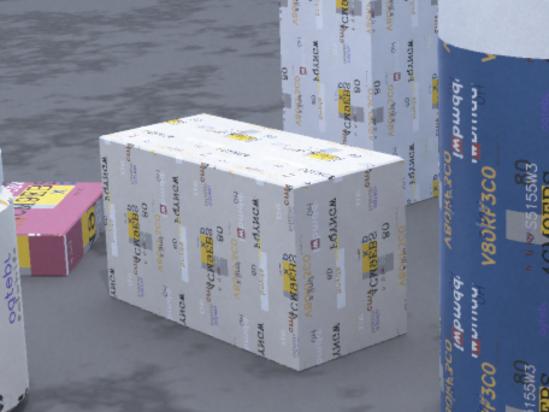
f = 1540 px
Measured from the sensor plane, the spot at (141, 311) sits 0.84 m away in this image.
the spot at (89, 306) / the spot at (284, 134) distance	0.145 m
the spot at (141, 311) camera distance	0.84 m
